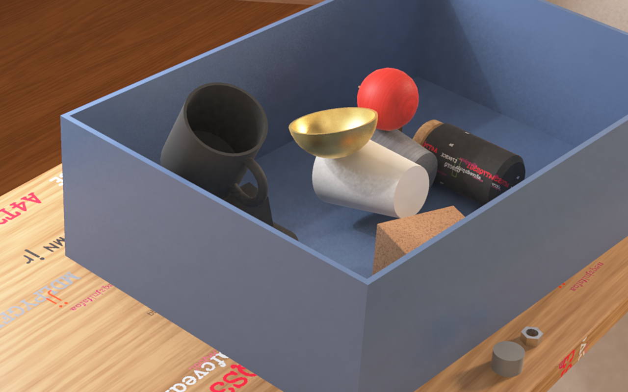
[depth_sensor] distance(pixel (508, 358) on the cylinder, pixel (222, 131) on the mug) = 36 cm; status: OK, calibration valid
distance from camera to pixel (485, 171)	170 cm
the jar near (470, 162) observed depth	171 cm
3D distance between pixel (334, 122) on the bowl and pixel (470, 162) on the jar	17 cm
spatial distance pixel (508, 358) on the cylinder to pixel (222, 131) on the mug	36 cm
